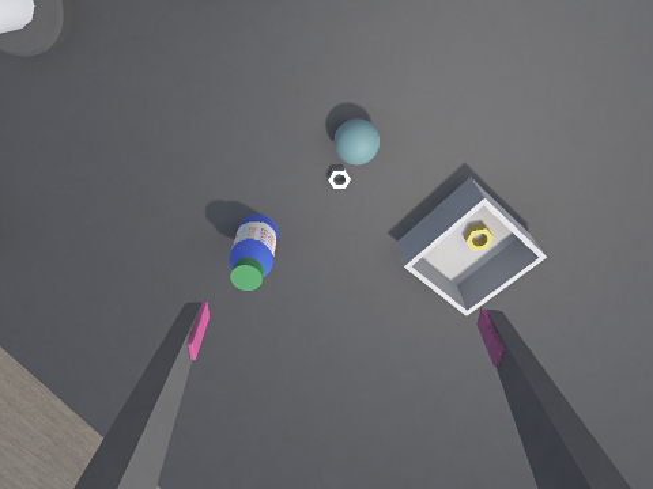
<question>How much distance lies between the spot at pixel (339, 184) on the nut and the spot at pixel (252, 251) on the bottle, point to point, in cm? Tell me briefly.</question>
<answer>~11.4 centimetres</answer>
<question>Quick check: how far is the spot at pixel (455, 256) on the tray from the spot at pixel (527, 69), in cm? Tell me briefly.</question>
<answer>Just about 20.4 centimetres.</answer>
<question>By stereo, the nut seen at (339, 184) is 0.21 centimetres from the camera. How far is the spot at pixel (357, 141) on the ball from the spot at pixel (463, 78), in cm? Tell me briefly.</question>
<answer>About 11.7 centimetres.</answer>
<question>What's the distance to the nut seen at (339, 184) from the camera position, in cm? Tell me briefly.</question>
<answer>That 0.21 centimetres doesn't fit this picture. I'd estimate 46.7 centimetres.</answer>
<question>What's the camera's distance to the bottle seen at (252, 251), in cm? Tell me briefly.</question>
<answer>The bottle seen at (252, 251) sits about 43.6 centimetres away.</answer>
